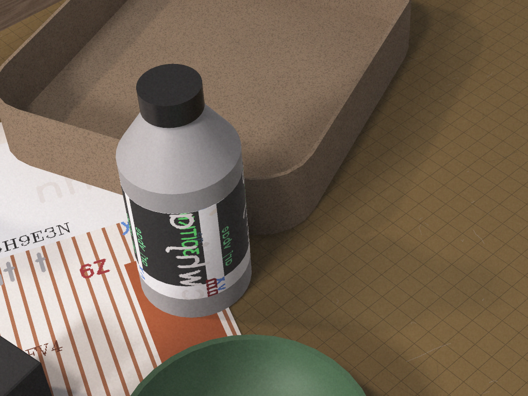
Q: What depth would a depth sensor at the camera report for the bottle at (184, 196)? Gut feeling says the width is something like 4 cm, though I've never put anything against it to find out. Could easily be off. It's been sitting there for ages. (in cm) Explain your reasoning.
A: Actual size ≈ 5.9 cm
Endpoints: (124, 201), (244, 179)
Size in pixels = sqrt((244 - 124)^2 + (201 - 179)^2) = 122 px
Focal length ≈ 1050 px
Depth = focal length * actual size / size in pixels = 1050 * 5.9 / 122 = 50.8 cm
